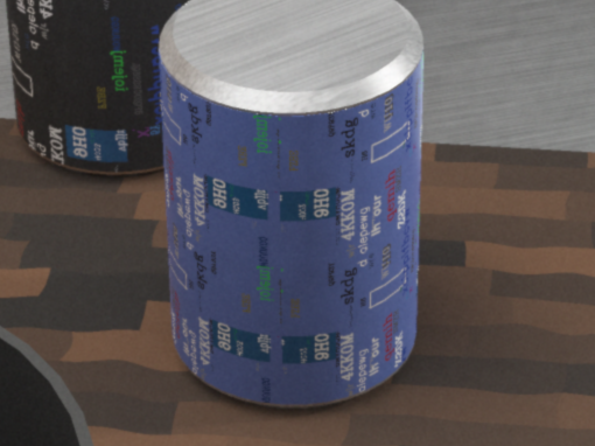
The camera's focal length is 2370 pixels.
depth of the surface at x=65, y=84 approx. 77.3 centimeters
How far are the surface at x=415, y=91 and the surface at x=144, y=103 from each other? approx. 14.5 centimeters
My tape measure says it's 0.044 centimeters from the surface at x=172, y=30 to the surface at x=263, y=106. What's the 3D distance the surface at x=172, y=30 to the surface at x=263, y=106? I think there's been a mix-up: it looks like 4.4 centimeters, not 0.044 centimeters.
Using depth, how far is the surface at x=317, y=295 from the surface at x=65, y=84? approx. 14.8 centimeters
